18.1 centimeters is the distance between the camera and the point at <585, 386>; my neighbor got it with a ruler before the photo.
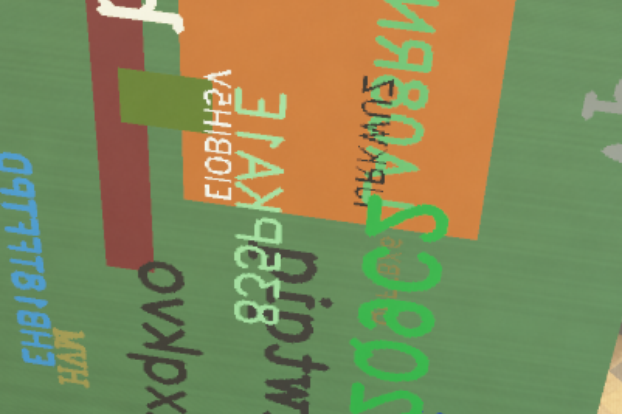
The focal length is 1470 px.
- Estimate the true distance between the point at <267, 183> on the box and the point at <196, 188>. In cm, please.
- 0.9 centimeters
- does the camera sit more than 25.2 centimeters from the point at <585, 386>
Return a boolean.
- false
